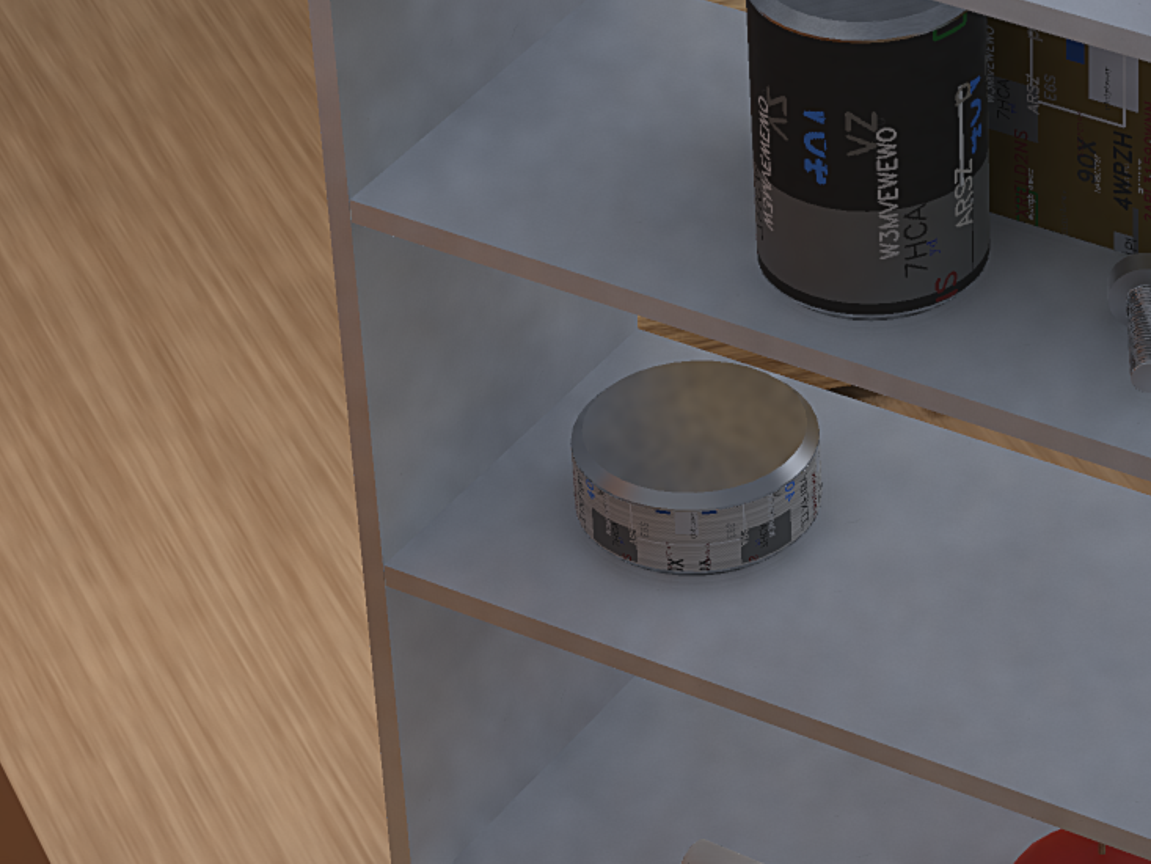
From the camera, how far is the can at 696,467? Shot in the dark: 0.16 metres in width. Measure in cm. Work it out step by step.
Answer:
True size ≈ 8.3 cm
Edge pixels: (573, 468), (820, 468)
Size in the image = 820 − 573 = 247 px
Focal length ≈ 5480 px
Depth = focal length × true size / size in the image = 5480 × 8.3 / 247 = 184.1 cm
